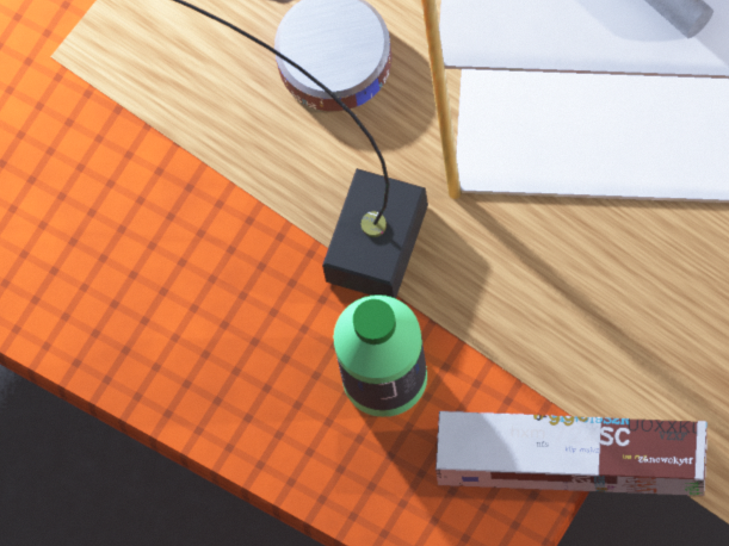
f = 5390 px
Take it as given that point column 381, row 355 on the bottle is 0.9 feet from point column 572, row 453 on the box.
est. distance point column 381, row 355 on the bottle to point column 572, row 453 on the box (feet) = 0.9
